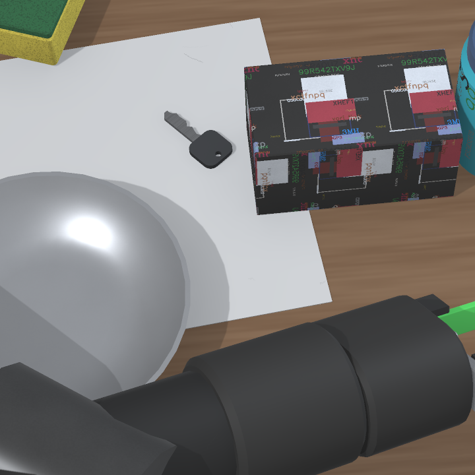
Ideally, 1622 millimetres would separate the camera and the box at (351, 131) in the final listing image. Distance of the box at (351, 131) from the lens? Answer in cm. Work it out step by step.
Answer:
True span ≈ 12.4 cm
Edges: (248, 141), (459, 121)
Span in the image = √((459 − 248)² + (141 − 121)²) = 212 px
Focal length ≈ 1560 px
Distance from the camera = focal length × true span / span in the image = 1560 × 12.4 / 212 = 91.2 cm
